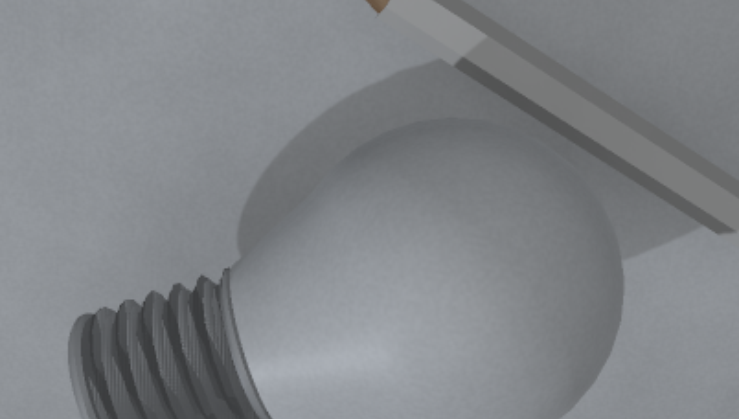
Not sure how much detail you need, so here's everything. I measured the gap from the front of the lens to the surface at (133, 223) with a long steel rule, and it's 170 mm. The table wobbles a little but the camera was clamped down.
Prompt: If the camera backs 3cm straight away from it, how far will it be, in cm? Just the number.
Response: 20

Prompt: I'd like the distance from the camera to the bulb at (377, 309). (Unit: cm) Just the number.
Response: 12.7

